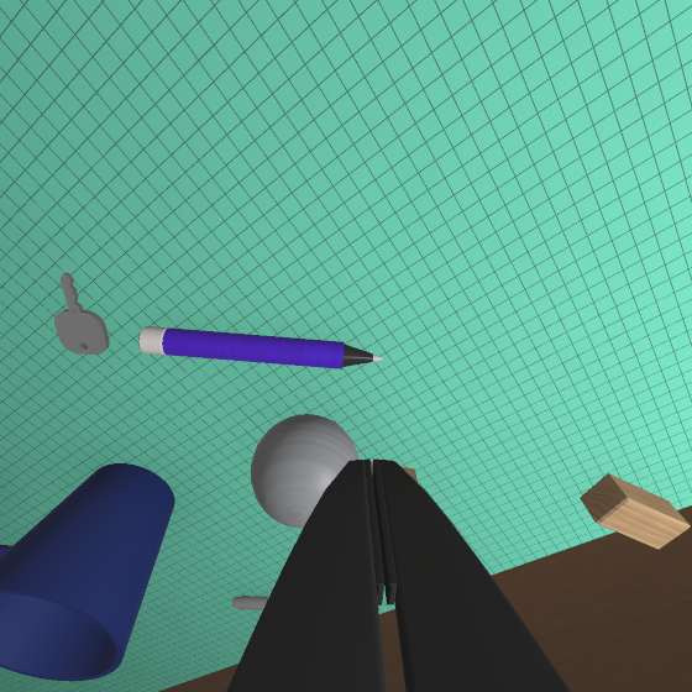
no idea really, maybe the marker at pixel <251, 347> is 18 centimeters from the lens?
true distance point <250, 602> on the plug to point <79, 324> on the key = 26.6 centimeters
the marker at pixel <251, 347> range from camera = 20.1 centimeters
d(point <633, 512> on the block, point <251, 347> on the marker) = 25.6 centimeters
